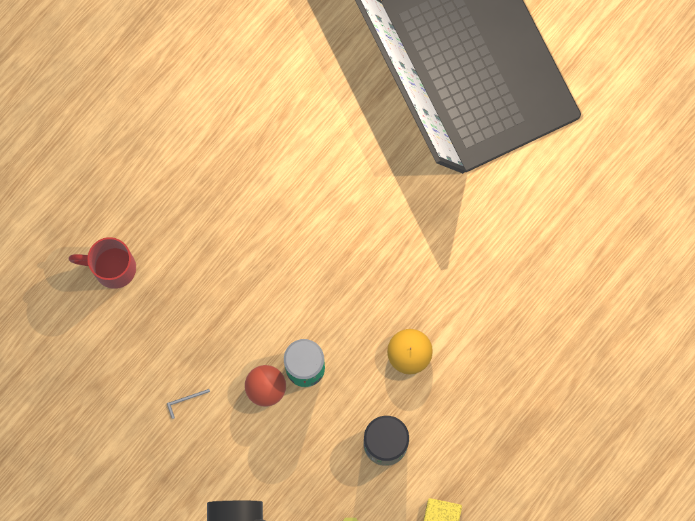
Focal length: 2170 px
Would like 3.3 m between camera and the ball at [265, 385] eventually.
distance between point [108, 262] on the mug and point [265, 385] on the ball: 0.35 m
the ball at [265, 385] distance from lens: 3.58 m
